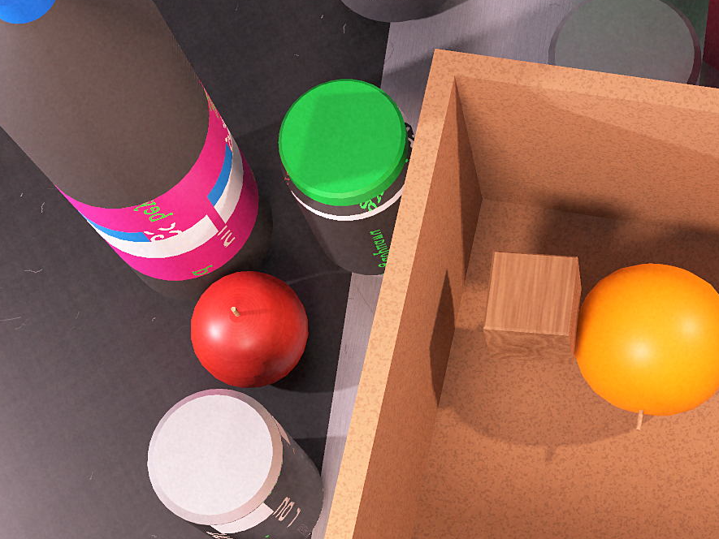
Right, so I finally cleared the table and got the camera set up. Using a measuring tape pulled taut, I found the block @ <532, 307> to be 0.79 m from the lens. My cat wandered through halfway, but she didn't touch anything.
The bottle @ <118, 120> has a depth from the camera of 0.7 m.
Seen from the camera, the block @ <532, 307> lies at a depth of 0.79 m.
